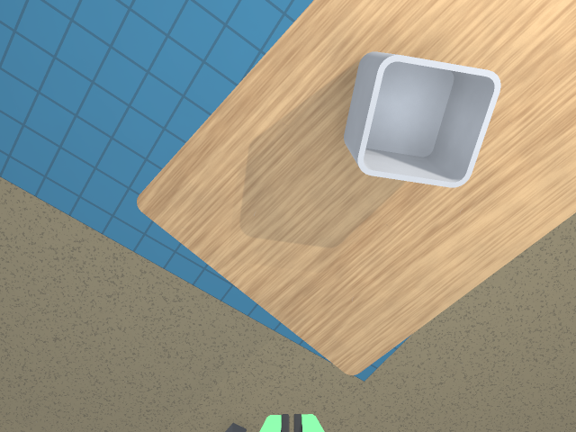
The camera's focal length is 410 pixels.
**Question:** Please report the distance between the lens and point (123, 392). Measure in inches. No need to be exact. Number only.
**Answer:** 66

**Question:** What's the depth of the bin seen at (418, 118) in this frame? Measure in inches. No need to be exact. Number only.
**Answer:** 16

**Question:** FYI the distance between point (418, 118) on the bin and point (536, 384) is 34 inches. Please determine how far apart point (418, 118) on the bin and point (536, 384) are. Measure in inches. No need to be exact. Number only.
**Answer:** 34

